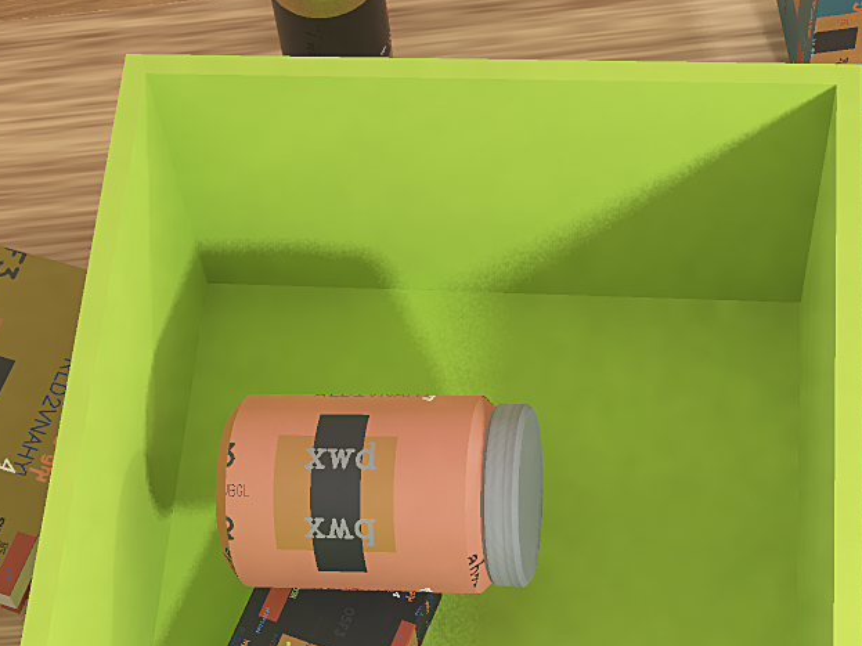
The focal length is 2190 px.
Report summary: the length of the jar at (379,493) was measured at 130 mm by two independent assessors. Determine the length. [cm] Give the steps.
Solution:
True size ≈ 13.0 cm, as given
So the length is 13.0 cm.
